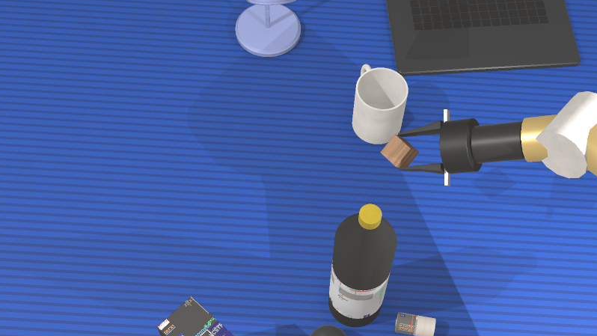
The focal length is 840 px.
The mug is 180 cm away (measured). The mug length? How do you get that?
Depth = 180.0 cm (your figure)
Endpoints: (371, 143), (386, 68)
Size in the image = √((386 - 371)² + (143 - 68)²) = 76 px
Real size = depth · size in the image / focal length = 180.0 · 76 / 840 = 16.3 cm
